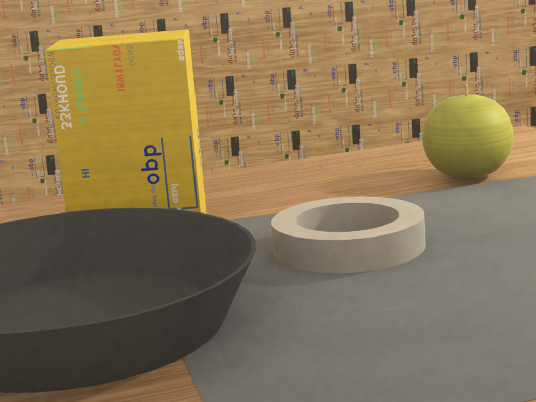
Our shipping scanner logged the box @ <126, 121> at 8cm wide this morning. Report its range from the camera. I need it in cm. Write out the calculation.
Real span ≈ 8.0 cm (as stated)
Edges: (56, 134), (197, 120)
Span in pixels = sqrt((197 - 56)^2 + (134 - 120)^2) = 142 px
Focal length ≈ 1110 px
Distance = focal length * real span / span in pixels = 1110 * 8.0 / 142 = 62.5 cm
